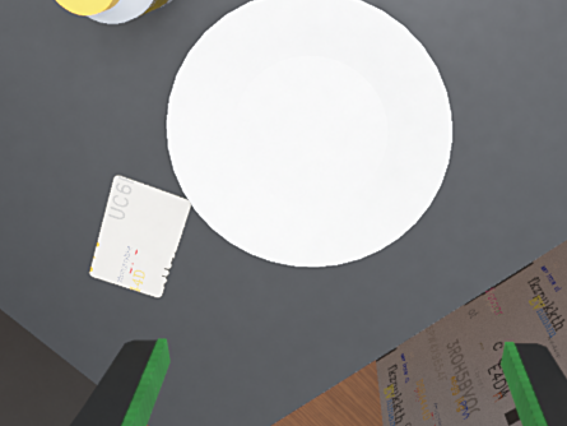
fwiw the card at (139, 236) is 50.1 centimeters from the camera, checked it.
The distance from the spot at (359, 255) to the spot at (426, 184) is 7.7 centimeters.
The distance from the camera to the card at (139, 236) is 50.1 centimeters.
